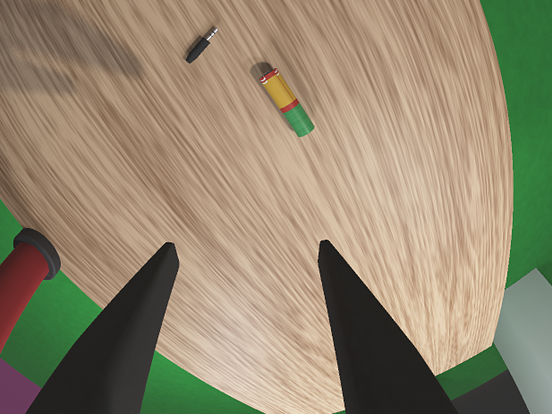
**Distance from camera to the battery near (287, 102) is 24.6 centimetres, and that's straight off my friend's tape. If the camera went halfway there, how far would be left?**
12.3 centimetres.

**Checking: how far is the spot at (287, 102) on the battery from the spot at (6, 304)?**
42.6 centimetres.

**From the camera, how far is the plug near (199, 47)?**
22.4 centimetres.

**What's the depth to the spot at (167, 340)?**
45.9 centimetres.

